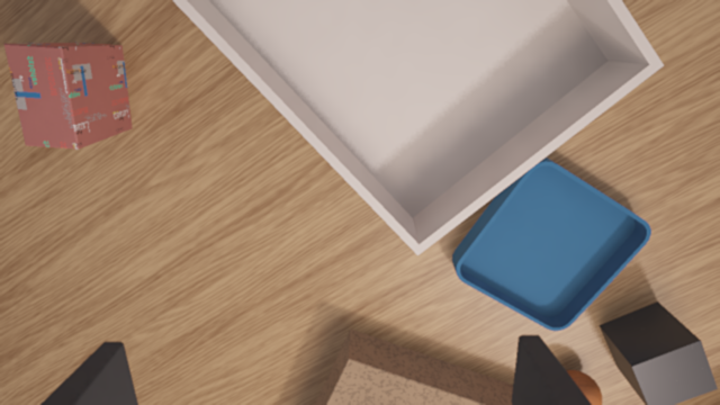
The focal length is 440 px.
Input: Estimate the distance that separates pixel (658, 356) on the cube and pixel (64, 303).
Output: 523 millimeters.
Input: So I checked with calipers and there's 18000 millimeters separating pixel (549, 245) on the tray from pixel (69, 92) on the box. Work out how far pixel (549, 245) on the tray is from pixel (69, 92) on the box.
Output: I think there's been a mix-up: it looks like 377 millimeters, not 18000 millimeters.
